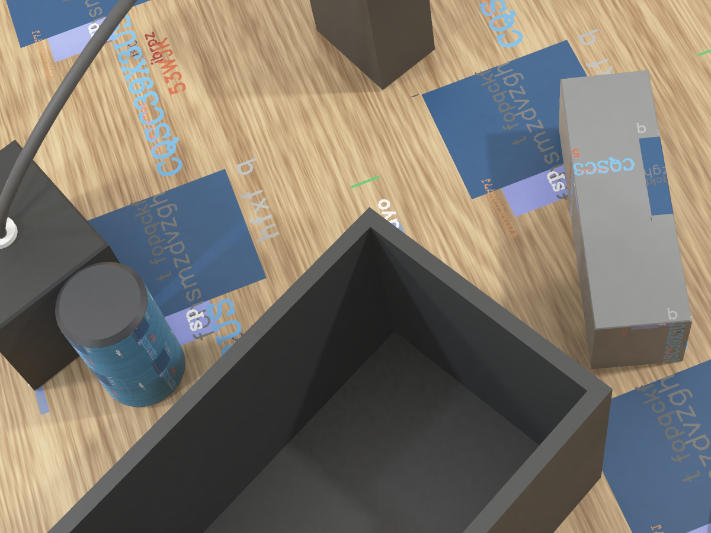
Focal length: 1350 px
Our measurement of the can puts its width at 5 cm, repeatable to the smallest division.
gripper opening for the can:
5 cm
